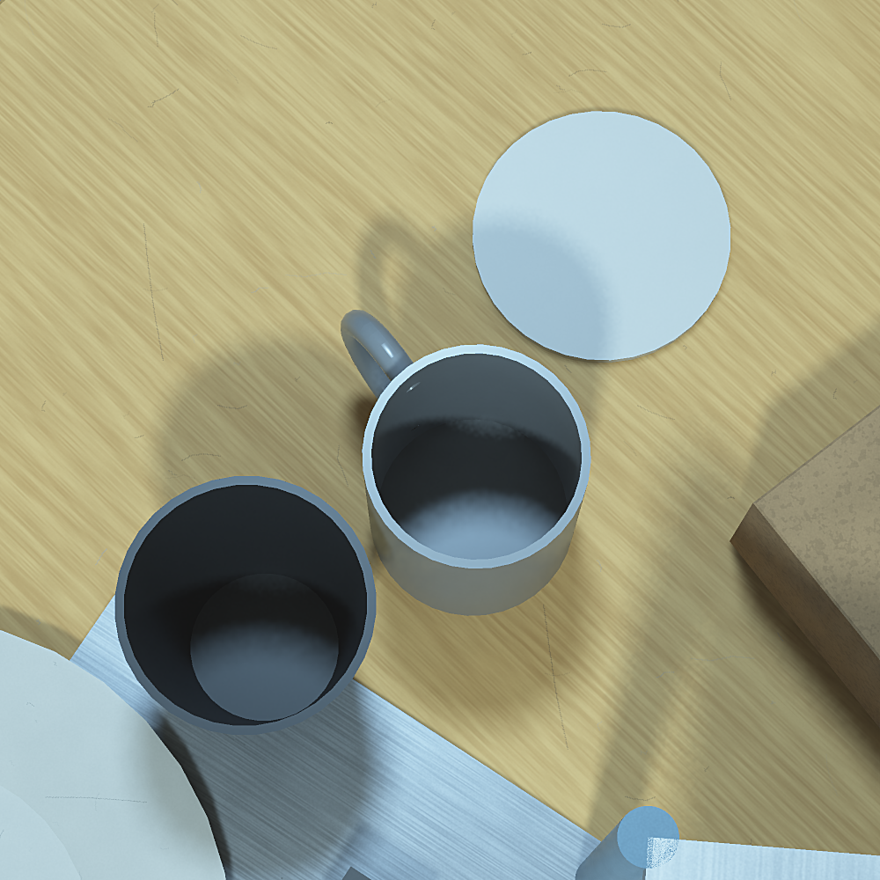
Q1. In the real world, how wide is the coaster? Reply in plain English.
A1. Close to 9.6 centimetres.

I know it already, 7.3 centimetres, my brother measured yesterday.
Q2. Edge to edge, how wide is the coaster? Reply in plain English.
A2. It's 7.3 centimetres, as stated.

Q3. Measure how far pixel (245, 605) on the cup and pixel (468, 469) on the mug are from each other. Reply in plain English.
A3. It comes to 7.3 centimetres.

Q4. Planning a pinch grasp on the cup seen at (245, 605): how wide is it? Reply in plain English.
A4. 6.4 centimetres wide.

